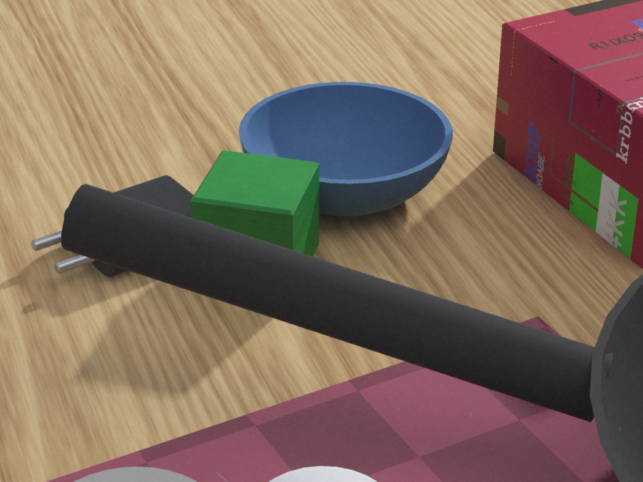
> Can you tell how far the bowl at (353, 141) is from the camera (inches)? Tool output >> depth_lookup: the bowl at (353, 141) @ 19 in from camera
19 in
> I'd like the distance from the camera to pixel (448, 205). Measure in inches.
18.2 in
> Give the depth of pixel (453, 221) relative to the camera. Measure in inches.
17.9 in
